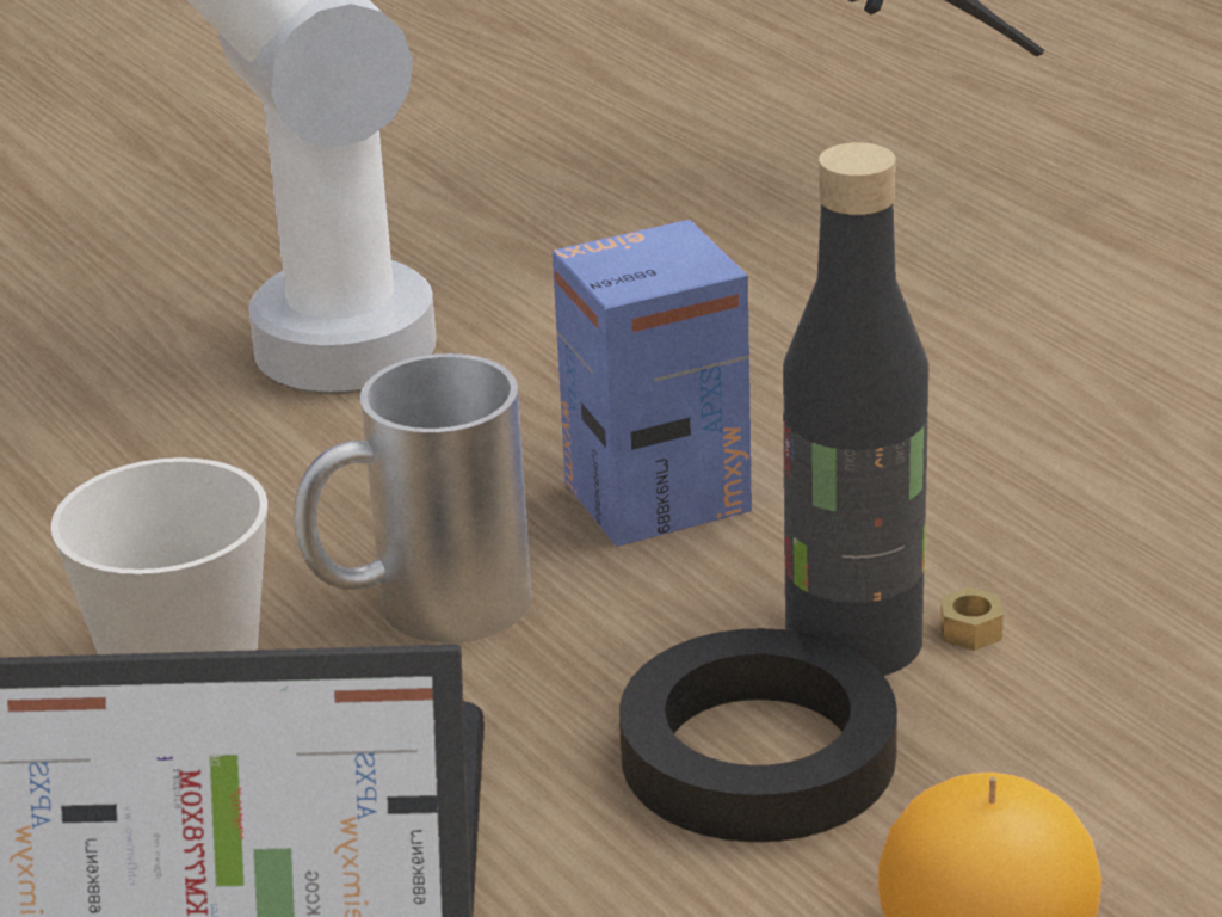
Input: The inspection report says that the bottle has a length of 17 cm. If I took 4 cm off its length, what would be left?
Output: 13 cm
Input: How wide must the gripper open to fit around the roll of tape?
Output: roughly 8.6 cm
